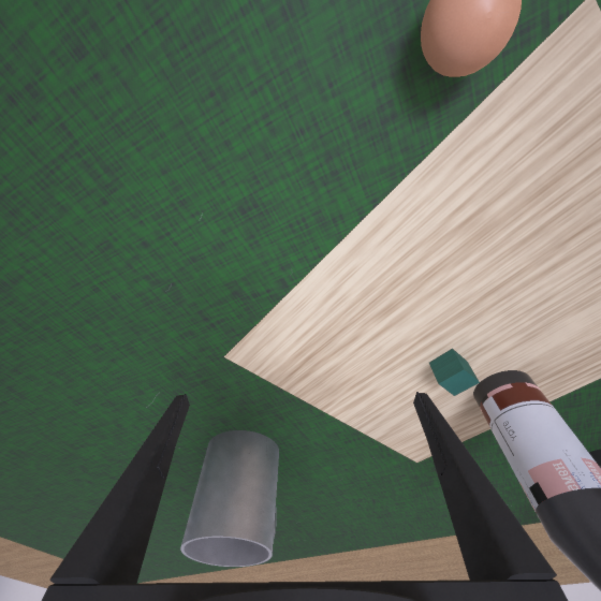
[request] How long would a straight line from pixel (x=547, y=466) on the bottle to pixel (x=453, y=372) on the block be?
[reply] Just about 0.09 m.
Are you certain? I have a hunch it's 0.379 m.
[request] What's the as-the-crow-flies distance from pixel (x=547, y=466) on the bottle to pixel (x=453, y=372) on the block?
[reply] 0.09 m or so.
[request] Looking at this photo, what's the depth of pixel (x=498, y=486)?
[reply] About 0.442 m from the camera.
